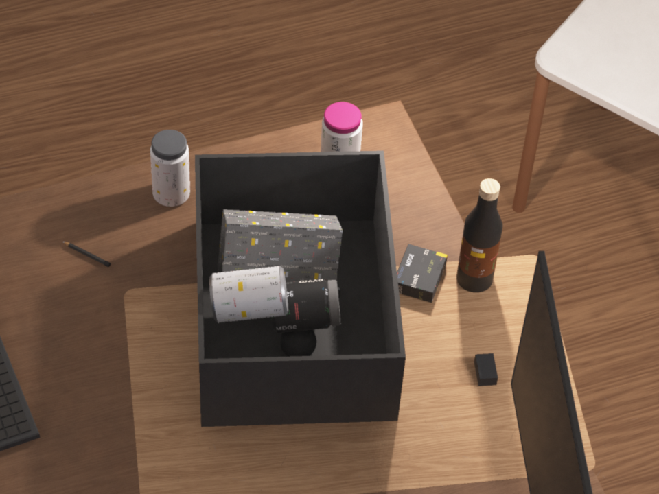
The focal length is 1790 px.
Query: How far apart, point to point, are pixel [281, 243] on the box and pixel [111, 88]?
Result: 1.44 m
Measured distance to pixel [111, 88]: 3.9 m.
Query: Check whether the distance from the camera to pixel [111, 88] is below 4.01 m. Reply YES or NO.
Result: YES
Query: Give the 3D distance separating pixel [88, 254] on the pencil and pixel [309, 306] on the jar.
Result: 0.4 m
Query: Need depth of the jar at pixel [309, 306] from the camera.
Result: 2.58 m
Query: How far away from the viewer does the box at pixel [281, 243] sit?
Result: 2.63 m
